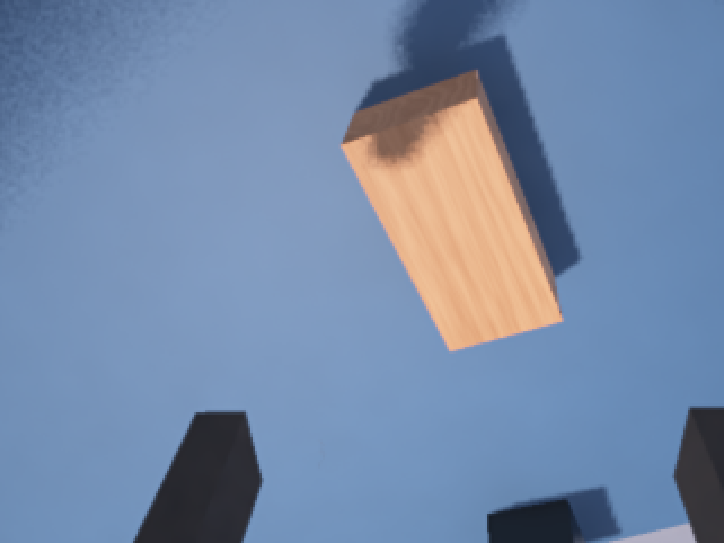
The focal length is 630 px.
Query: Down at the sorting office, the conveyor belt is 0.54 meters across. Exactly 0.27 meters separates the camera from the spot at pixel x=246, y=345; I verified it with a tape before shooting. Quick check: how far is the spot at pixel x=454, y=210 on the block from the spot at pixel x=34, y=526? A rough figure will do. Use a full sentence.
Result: The segment joining the spot at pixel x=454, y=210 on the block and the spot at pixel x=34, y=526 has a length of 0.3 meters.
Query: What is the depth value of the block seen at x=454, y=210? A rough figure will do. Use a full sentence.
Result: Measured from the camera, the block seen at x=454, y=210 is 0.19 meters away.
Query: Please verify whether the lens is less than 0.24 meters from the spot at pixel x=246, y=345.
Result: No
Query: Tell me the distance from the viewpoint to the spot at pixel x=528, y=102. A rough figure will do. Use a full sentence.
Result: The depth of the spot at pixel x=528, y=102 is 0.19 meters.
